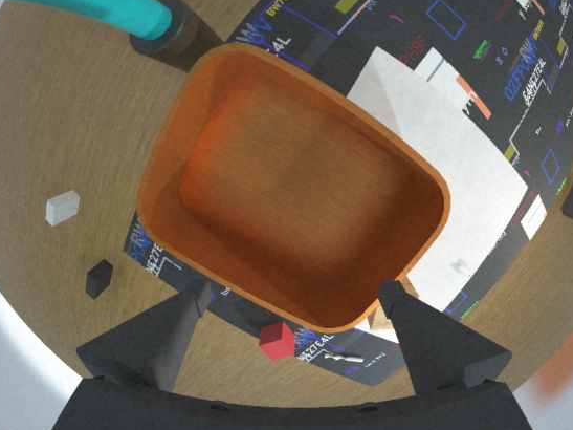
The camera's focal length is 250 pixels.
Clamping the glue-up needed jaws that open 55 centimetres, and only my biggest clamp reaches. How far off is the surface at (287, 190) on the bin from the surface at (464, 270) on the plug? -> Around 30 centimetres.
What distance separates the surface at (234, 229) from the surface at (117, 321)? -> Around 214 centimetres.
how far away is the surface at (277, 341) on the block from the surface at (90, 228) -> Around 173 centimetres.
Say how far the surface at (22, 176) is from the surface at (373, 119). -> Around 271 centimetres.
